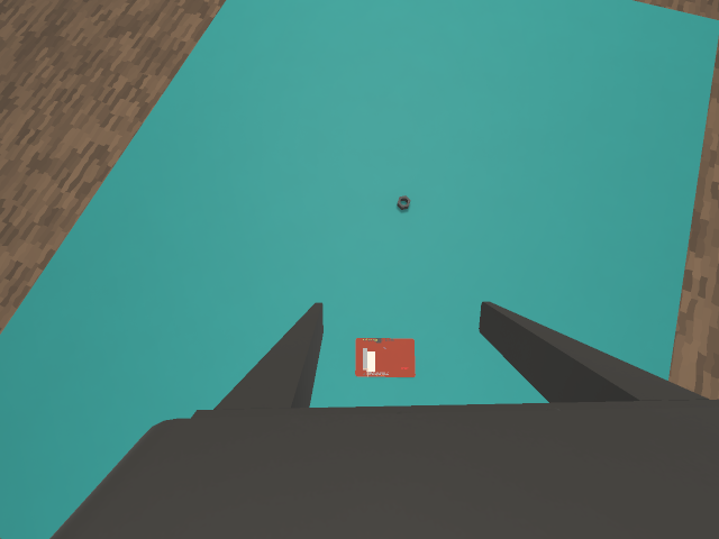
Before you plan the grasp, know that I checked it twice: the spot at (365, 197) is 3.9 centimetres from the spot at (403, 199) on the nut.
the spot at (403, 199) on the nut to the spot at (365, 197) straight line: 3.9 centimetres.
